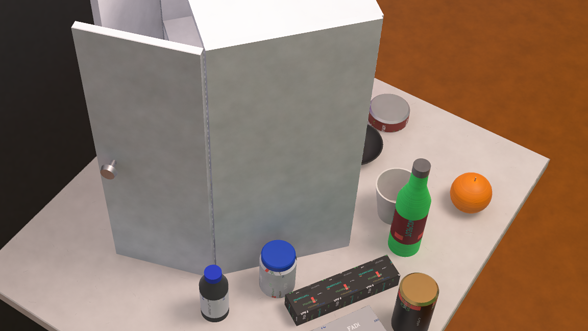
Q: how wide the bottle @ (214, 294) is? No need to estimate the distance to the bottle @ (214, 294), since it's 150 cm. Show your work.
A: Distance from the camera: about 150.0 cm (given)
Edges: (199, 293), (228, 292)
Apparent size = sqrt((228 - 199)^2 + (293 - 292)^2) = 29 px
Focal length: about 930 px
Physical size = distance from the camera * apparent size / focal length = 150.0 * 29 / 930 = 4.7 cm
